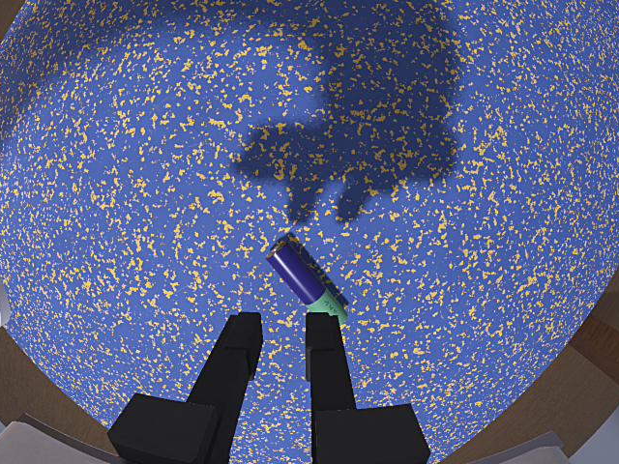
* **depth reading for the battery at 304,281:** 17.6 cm
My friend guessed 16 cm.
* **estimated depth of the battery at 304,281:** 17.6 cm
